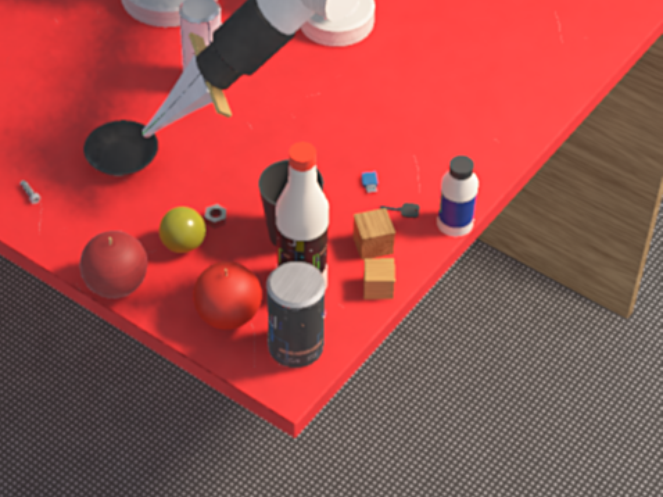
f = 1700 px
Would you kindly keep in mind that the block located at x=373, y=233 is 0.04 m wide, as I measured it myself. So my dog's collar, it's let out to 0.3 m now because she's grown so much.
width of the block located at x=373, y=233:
0.04 m.
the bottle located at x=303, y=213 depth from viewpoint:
1.64 m.
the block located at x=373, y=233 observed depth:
1.75 m.
